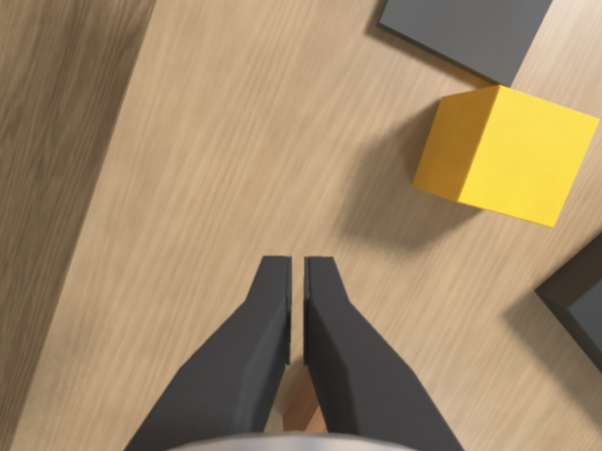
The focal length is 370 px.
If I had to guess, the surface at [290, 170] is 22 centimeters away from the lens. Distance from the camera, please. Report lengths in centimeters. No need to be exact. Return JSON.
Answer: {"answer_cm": 24}
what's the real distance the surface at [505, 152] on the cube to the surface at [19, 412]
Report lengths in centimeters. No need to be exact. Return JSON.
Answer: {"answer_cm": 150}
